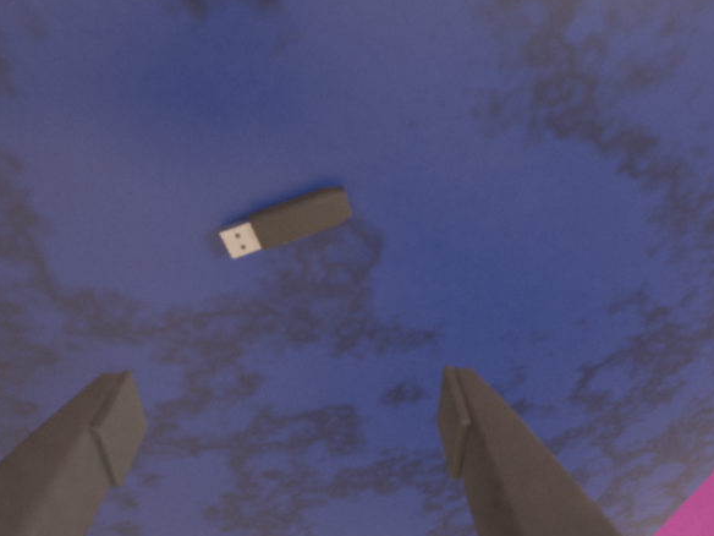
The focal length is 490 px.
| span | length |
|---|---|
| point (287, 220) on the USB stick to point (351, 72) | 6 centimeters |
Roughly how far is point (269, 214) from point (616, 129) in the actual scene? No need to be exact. 15 centimeters
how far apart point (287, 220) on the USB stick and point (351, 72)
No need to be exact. 6 centimeters
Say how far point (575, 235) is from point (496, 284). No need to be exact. 4 centimeters
